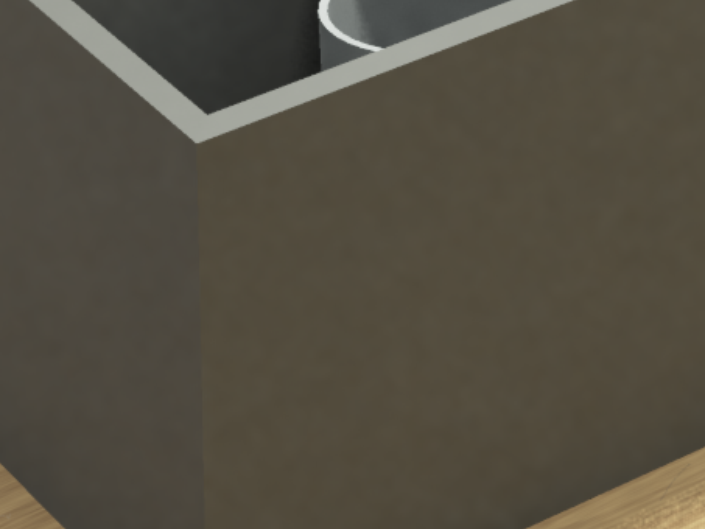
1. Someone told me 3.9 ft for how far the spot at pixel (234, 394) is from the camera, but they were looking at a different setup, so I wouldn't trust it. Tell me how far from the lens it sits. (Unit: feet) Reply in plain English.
Seen from the camera, the spot at pixel (234, 394) lies at a depth of 4.3 ft.
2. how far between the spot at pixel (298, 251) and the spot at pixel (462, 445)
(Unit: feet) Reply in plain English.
Between the spot at pixel (298, 251) and the spot at pixel (462, 445), the distance is 0.4 ft.
